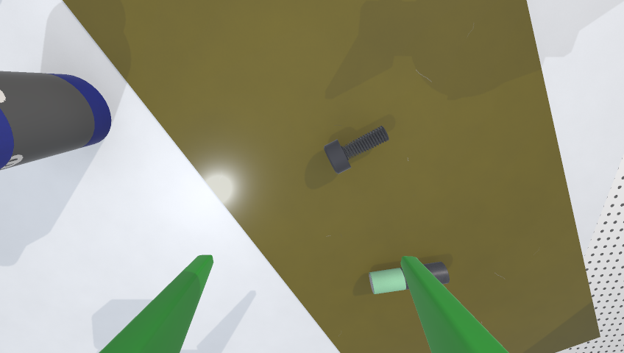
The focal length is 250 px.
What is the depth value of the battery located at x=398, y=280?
The depth is 8.3 inches.
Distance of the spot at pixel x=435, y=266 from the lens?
Approximately 8.4 inches.
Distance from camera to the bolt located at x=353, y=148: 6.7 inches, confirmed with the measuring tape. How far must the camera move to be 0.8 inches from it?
It works out to 5.9 inches.
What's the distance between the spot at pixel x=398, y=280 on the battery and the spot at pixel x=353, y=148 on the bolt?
I get 4.9 inches.
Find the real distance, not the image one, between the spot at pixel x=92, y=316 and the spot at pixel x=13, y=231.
I get 4.1 inches.
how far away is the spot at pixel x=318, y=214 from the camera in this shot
The camera is 8 inches from the spot at pixel x=318, y=214.
